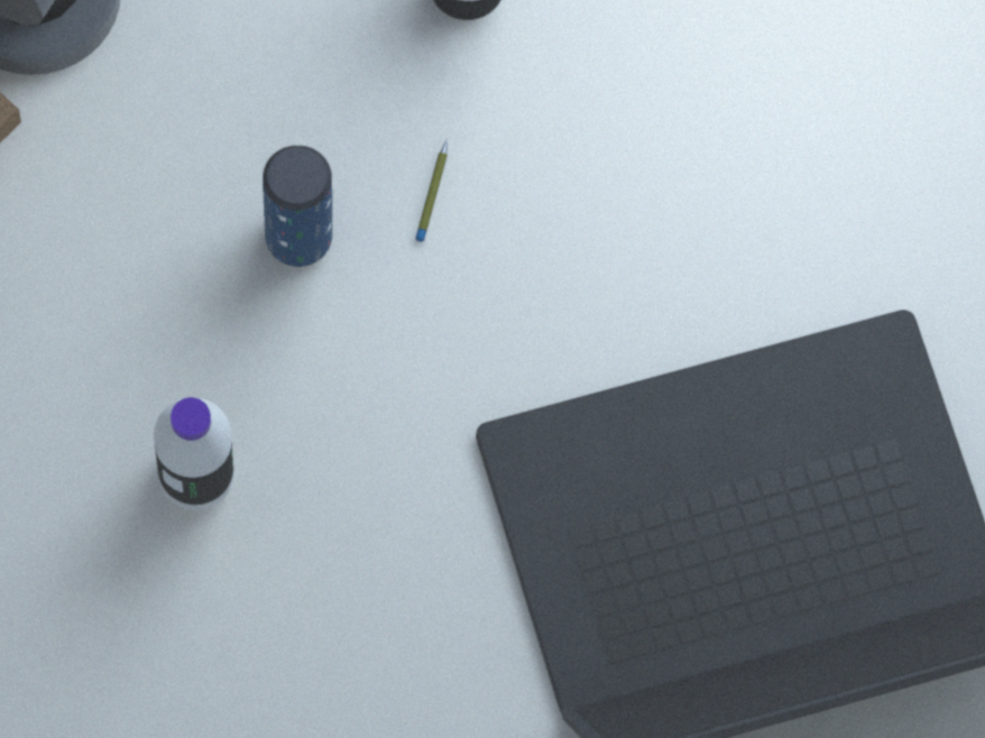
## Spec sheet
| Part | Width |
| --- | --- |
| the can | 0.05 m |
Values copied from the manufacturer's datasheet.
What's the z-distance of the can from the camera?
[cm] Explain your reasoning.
Physical span ≈ 5.0 cm, as given
Endpoints: (264, 206), (331, 205)
Span in the image = √((331 - 264)² + (206 - 205)²) = 67 px
Focal length ≈ 4880 px
Depth = focal length · physical span / span in the image = 4880 · 5.0 / 67 = 364.2 cm
